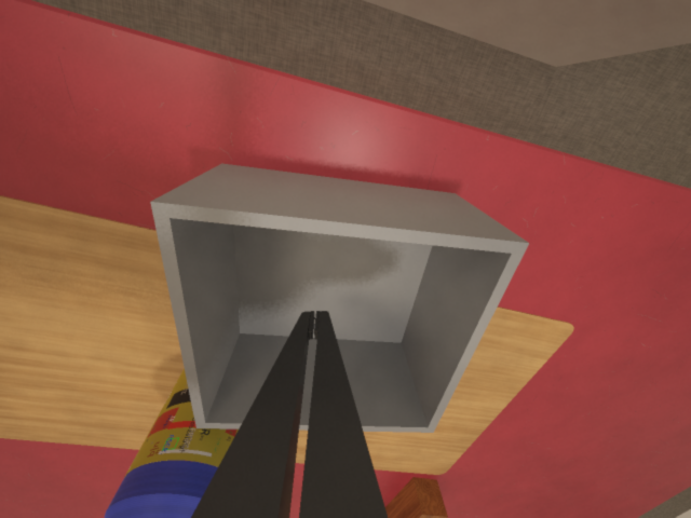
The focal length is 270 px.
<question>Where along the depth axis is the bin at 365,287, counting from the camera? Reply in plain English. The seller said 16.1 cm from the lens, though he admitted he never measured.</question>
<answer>The distance from the camera to the bin at 365,287 is 21.3 cm.</answer>
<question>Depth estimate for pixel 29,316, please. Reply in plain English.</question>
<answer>Pixel 29,316 has a depth from the camera of 21.1 cm.</answer>
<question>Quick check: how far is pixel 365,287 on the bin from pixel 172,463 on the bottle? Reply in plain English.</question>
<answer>Measured in 3D, the distance from pixel 365,287 on the bin to pixel 172,463 on the bottle is 15.6 cm.</answer>
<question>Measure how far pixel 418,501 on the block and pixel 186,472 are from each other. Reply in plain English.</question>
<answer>Going straight from pixel 418,501 on the block to pixel 186,472 covers 33.5 cm.</answer>
